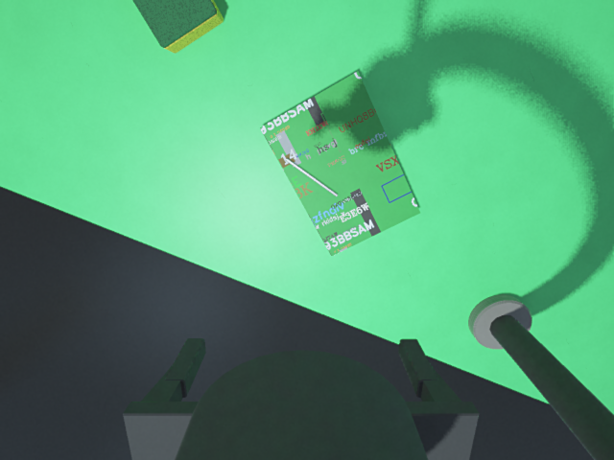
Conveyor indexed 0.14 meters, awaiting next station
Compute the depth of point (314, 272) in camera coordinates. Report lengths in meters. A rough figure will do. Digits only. 0.49
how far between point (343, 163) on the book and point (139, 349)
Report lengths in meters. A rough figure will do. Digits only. 1.54
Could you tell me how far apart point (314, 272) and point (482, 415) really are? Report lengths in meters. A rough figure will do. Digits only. 1.72
